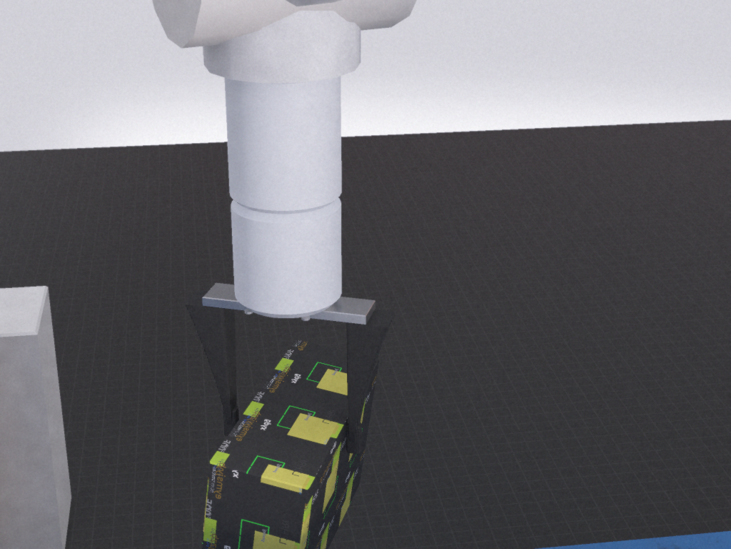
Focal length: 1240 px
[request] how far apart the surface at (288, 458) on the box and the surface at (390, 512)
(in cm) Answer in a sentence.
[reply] Taking depth into account, the surface at (288, 458) on the box and the surface at (390, 512) are 167.9 cm apart.
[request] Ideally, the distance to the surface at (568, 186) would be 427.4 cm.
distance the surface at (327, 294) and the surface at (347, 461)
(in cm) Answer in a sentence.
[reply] The vector from the surface at (327, 294) to the surface at (347, 461) has a length of 13.5 cm.
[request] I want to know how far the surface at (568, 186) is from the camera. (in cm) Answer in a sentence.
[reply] The camera is separated from the surface at (568, 186) by 404.2 cm.
